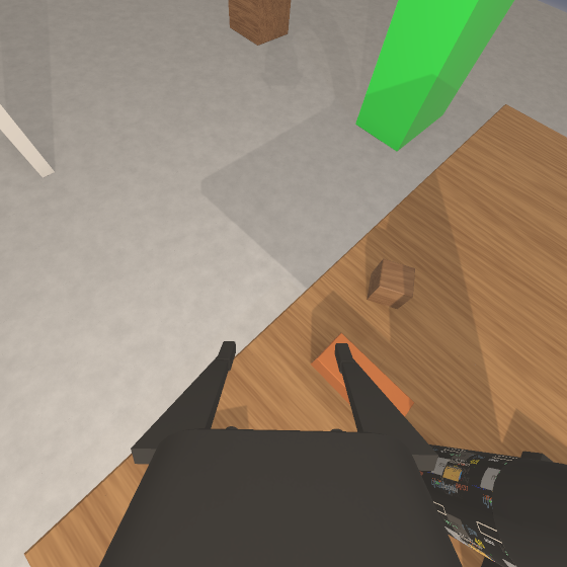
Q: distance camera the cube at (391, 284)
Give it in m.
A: 0.312 metres
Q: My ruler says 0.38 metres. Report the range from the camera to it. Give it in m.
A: 0.38 metres
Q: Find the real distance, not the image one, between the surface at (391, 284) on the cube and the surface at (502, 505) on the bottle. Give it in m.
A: 0.245 metres
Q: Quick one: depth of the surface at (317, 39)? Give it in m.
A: 2.454 metres
